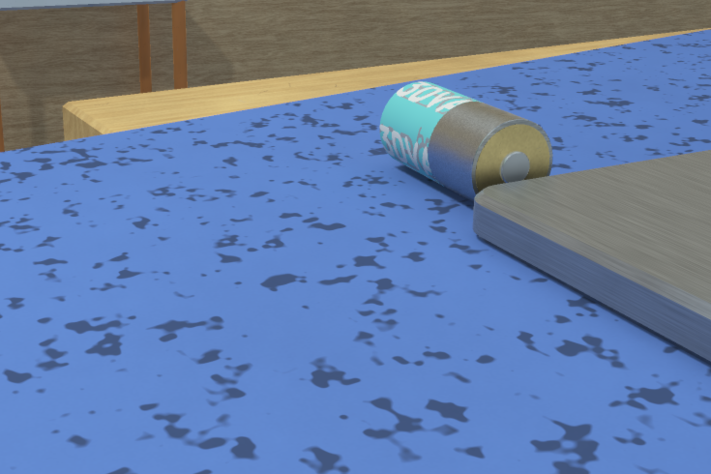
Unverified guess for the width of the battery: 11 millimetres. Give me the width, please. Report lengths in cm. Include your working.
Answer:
Depth ≈ 28.2 cm
Opposite edges: (449, 188), (481, 103)
Apparent size = √((481 − 449)² + (188 − 103)²) = 91 px
Focal length ≈ 1040 px
Real size = depth × apparent size / focal length = 28.2 × 91 / 1040 = 2.5 cm
